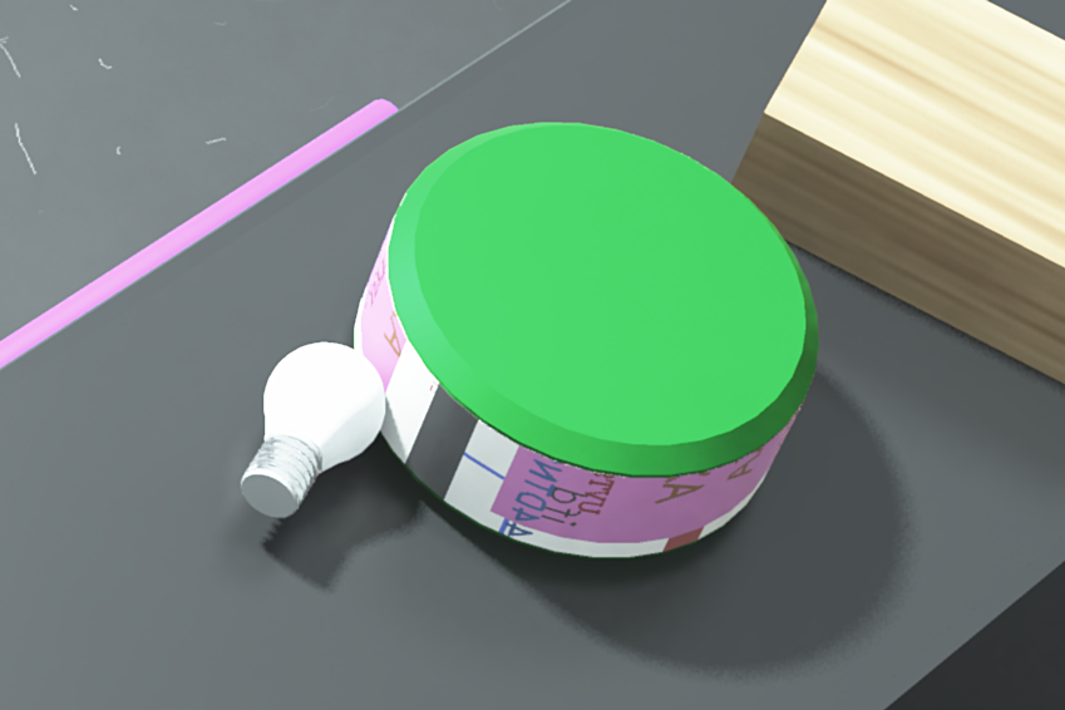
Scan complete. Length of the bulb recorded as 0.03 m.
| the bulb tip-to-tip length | 0.03 m |
